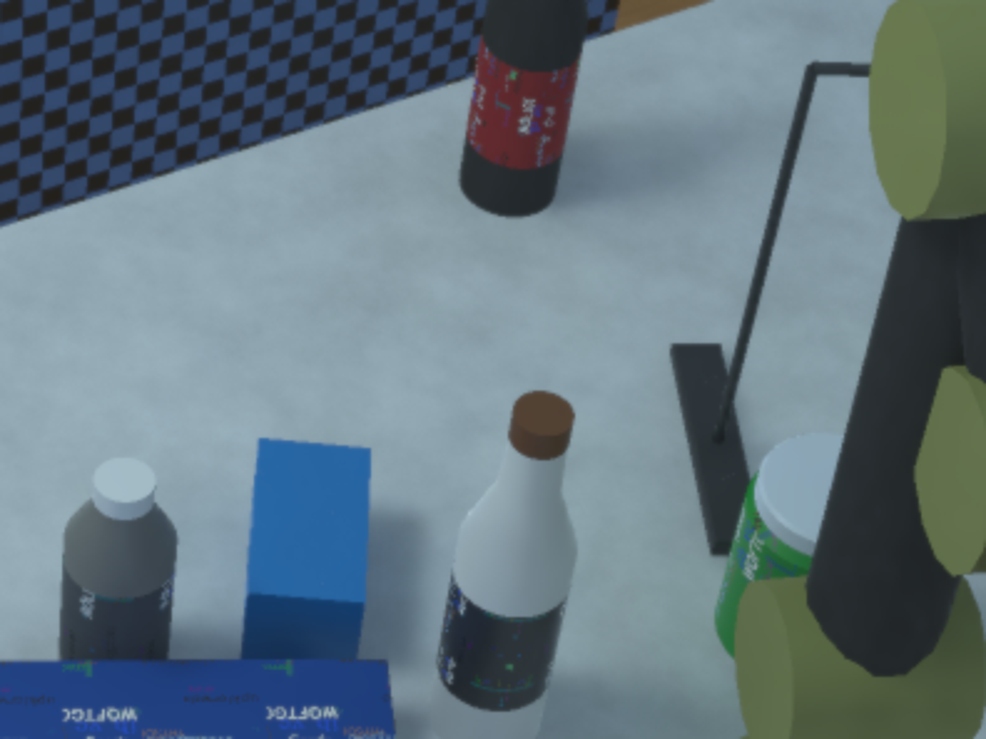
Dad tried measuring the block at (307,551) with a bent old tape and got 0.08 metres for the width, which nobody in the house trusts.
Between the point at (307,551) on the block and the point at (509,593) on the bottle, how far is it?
About 0.15 metres.
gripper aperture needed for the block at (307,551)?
About 0.06 metres.
